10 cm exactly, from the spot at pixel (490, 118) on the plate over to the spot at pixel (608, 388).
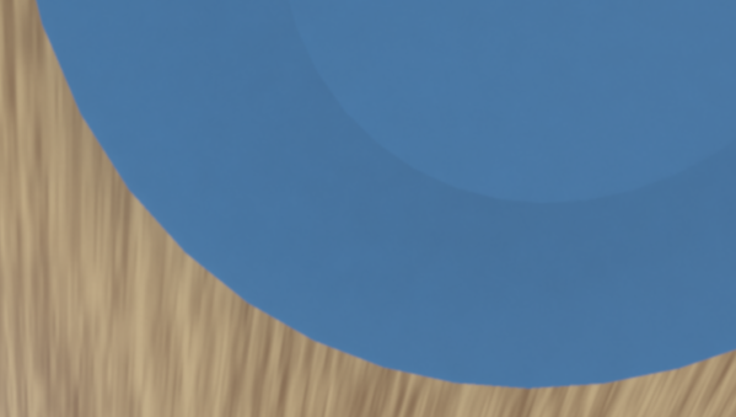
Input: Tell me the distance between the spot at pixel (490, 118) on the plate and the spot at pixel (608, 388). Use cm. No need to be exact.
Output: 10 cm
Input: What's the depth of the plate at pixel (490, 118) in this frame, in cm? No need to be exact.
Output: 19 cm
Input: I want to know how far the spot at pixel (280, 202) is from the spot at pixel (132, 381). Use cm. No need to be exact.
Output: 8 cm
